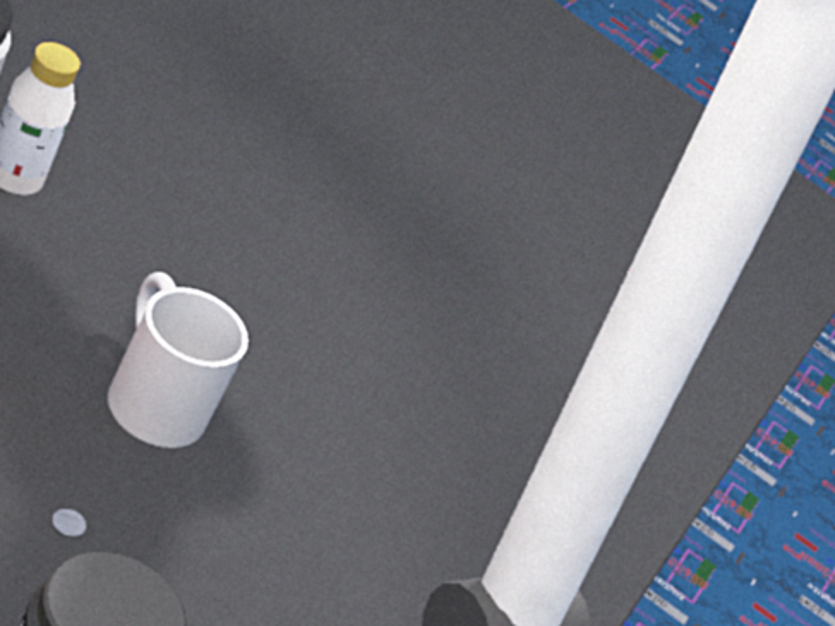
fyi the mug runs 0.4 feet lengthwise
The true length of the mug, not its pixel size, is 0.4 feet.
